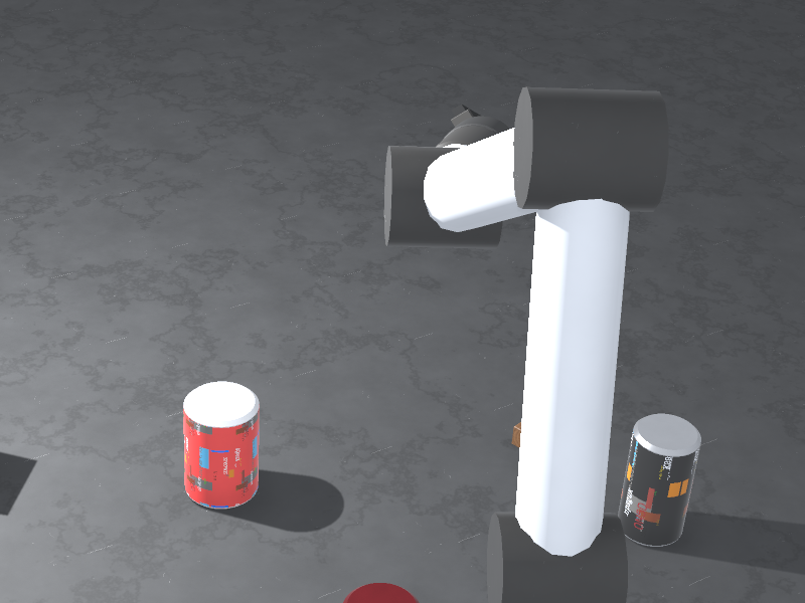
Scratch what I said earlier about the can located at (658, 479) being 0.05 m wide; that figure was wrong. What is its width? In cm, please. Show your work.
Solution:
Depth ≈ 148.7 cm
Edge pixels: (625, 473), (691, 486)
Span in pixels = sqrt((691 - 625)^2 + (486 - 473)^2) = 67 px
Focal length ≈ 1520 px
Actual span = depth * span in pixels / focal length = 148.7 * 67 / 1520 = 6.6 cm
